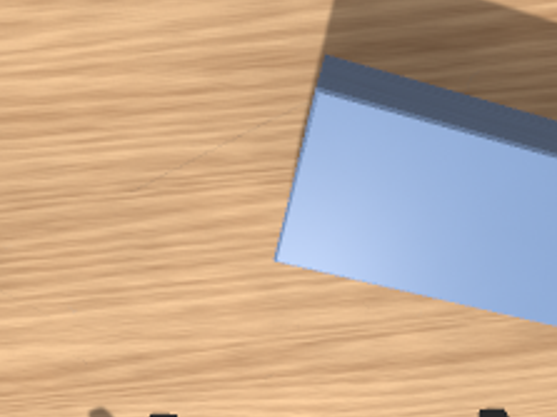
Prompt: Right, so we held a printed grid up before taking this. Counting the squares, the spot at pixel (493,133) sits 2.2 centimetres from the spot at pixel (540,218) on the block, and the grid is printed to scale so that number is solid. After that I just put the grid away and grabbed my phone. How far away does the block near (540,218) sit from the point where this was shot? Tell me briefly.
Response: It's 13.2 centimetres away.

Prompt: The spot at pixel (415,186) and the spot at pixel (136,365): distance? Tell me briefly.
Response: It comes to 10.9 centimetres.

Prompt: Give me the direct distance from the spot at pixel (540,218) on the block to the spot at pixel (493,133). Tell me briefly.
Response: I get 2.2 centimetres.

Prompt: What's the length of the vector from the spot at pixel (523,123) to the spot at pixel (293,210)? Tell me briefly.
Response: 5.5 centimetres

